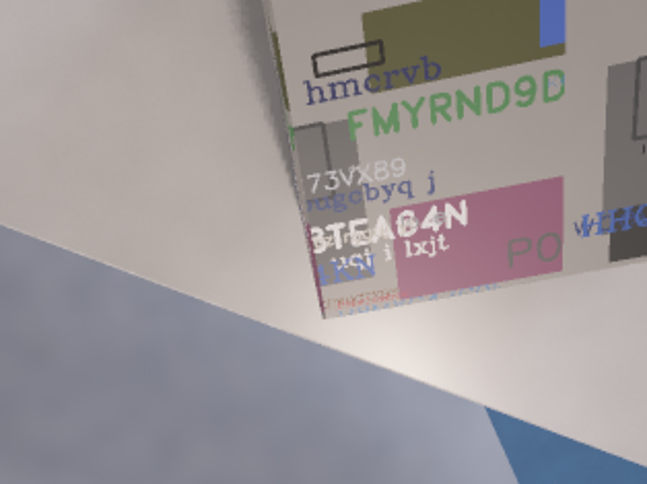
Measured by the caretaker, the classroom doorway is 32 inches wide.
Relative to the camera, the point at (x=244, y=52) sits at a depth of 8.9 inches.
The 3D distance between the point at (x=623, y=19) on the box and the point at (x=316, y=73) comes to 2.4 inches.
